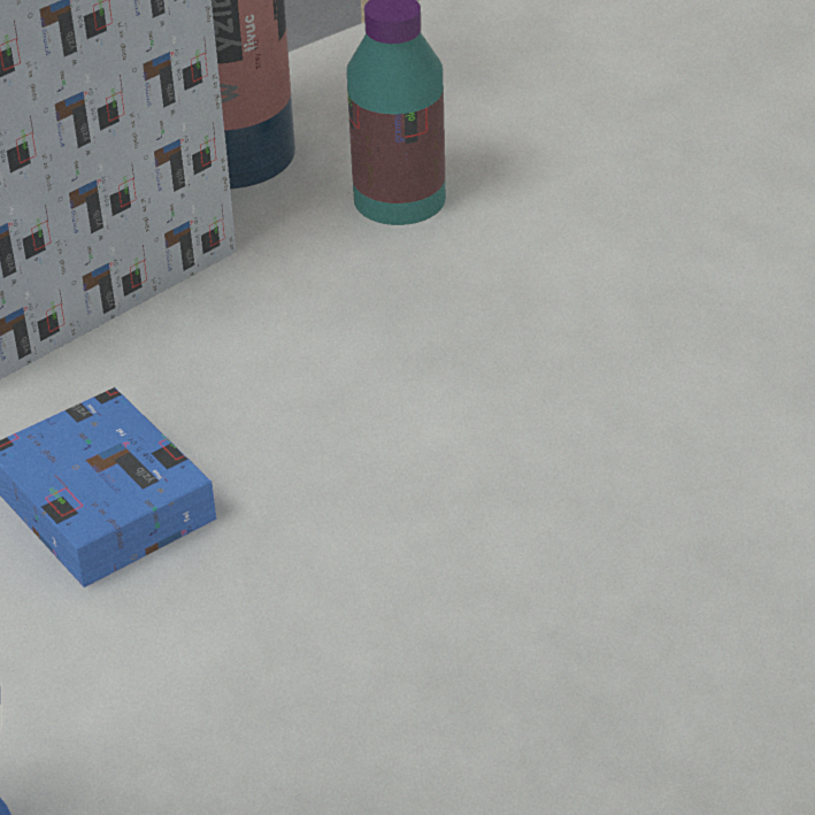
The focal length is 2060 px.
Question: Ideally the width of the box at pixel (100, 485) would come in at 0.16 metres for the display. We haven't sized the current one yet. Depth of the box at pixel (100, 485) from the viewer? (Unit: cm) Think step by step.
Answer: True size ≈ 7.5 cm
Edge pixels: (24, 522), (173, 445)
Size in the image = √((173 - 24)² + (522 - 445)²) = 168 px
Distance = focal length · true size / size in the image = 2060 · 7.5 / 168 = 92.0 cm
